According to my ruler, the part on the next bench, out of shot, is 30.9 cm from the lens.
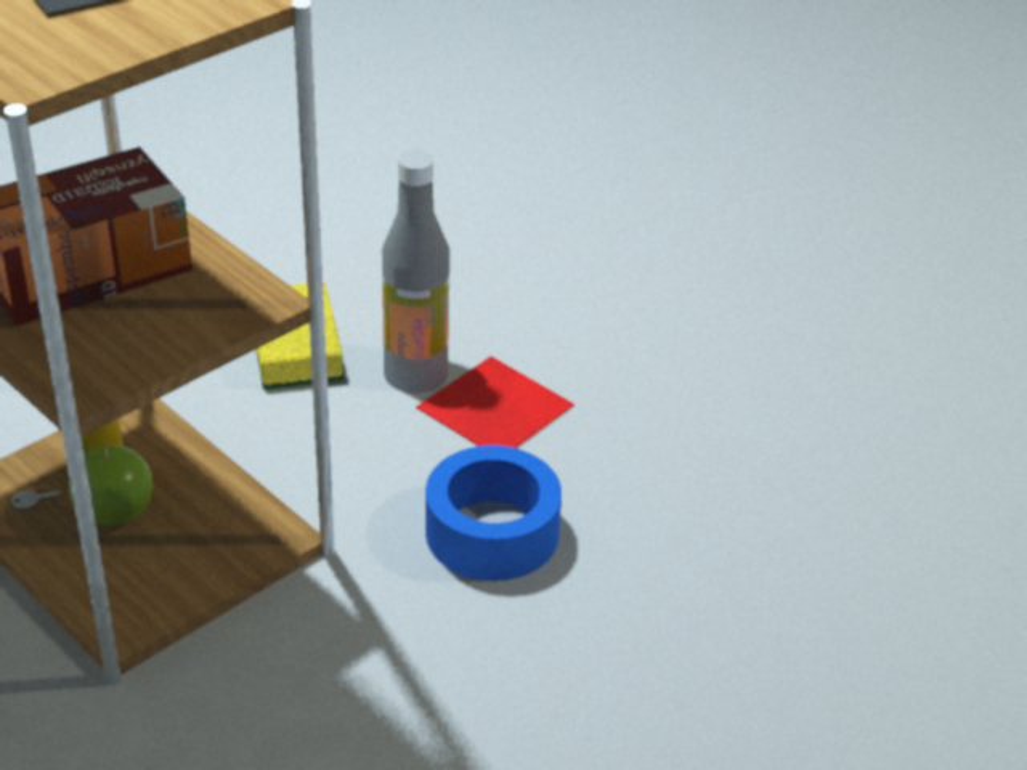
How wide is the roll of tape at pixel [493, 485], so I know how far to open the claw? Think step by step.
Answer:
Depth ≈ 136.8 cm
Endpoints: (426, 512), (560, 512)
Span in pixels = 560 - 426 = 134 px
Focal length ≈ 1700 px
Real span = depth · span in pixels / focal length = 136.8 · 134 / 1700 = 10.8 cm
